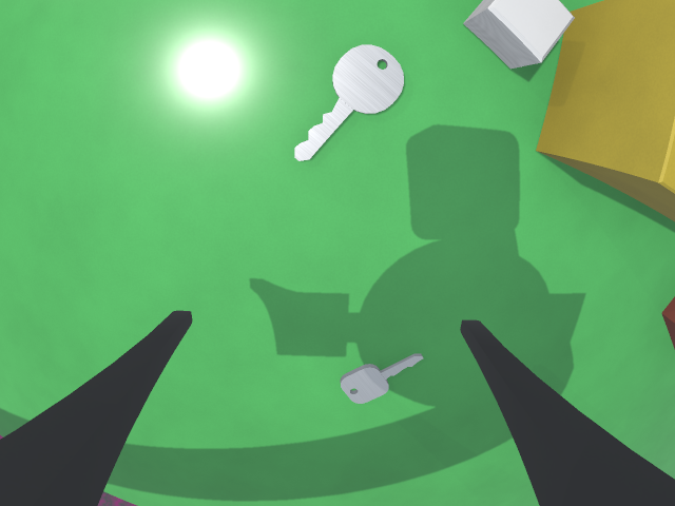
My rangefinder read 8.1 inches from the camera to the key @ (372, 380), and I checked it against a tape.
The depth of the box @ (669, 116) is 3.1 inches.
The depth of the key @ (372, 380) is 8.1 inches.
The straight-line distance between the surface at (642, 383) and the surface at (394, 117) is 12.4 inches.
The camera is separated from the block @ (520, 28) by 4.5 inches.
